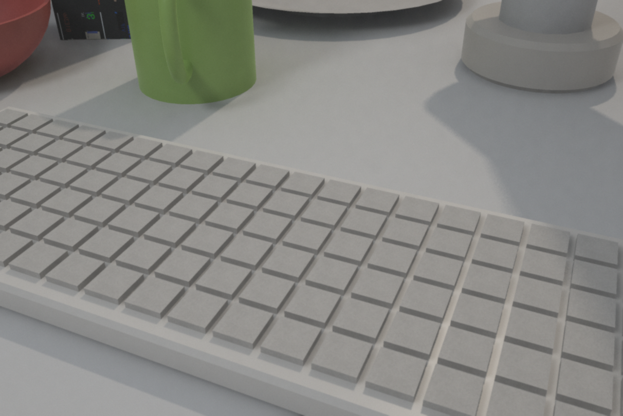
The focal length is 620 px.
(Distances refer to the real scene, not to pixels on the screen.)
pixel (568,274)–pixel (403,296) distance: 3in.
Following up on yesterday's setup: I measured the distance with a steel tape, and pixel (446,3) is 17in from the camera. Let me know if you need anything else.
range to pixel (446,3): 17in.
